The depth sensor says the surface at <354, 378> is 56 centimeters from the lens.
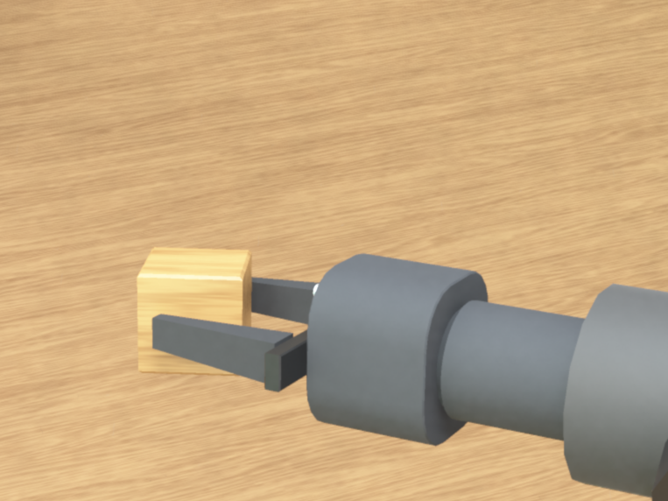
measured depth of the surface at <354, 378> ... 56 centimeters
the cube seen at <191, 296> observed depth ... 59 centimeters
